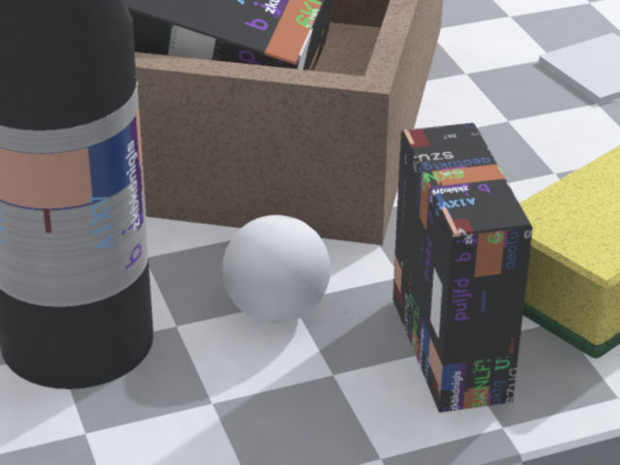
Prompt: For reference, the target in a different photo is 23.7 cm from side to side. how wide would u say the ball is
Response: approx. 4.1 cm

